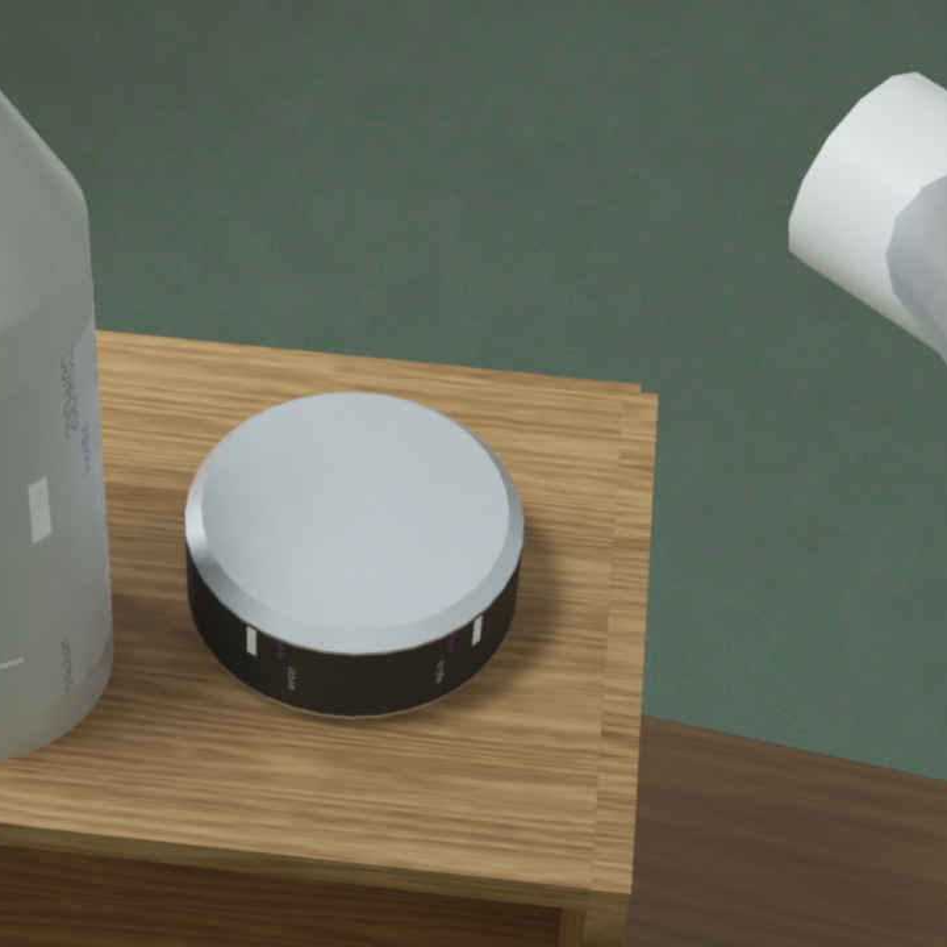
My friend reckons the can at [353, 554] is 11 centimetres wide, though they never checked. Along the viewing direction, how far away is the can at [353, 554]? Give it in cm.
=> about 69 centimetres
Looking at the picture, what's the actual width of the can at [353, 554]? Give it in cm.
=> about 8.3 centimetres
